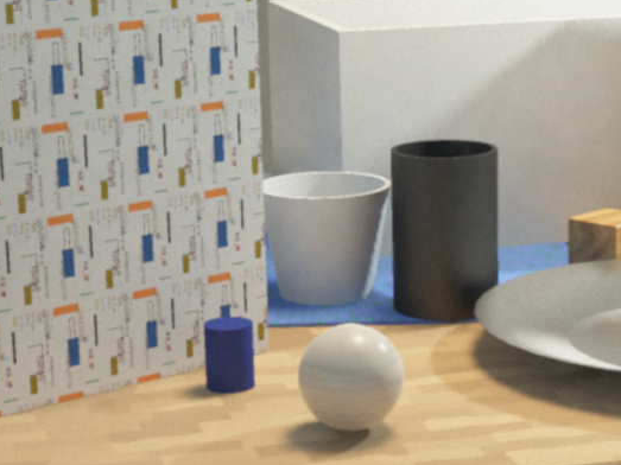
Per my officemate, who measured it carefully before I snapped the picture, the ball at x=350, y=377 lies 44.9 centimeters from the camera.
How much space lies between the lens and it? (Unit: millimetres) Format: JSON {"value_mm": 449}
